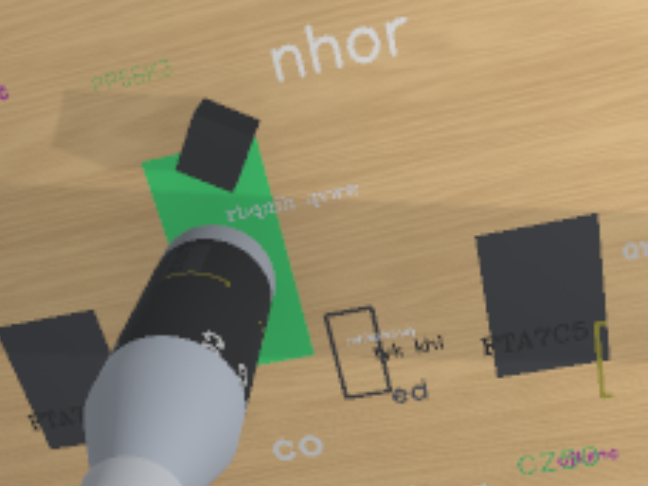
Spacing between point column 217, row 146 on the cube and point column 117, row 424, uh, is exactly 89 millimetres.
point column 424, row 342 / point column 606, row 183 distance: 72 millimetres.
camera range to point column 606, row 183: 258 millimetres.
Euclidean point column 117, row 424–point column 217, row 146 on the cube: 89 millimetres.
